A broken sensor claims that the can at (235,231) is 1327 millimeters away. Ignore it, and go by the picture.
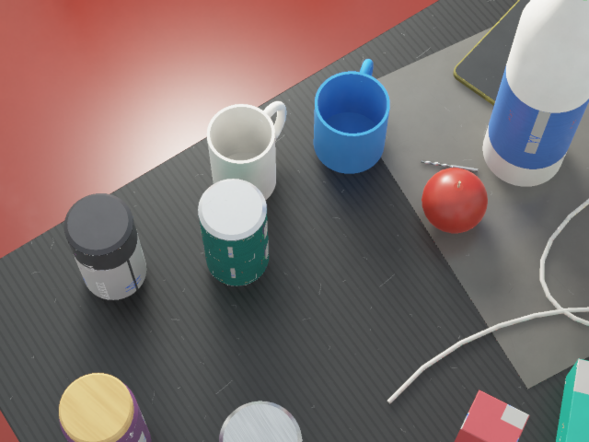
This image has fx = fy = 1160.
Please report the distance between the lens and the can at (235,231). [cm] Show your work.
True span ≈ 6.3 cm
Endpoints: (203, 237), (267, 227)
Apparent span = √((267 − 203)² + (237 − 227)²) = 65 px
Depth = focal length × true span ÷ apparent span = 1160 × 6.3 ÷ 65 = 112.4 cm
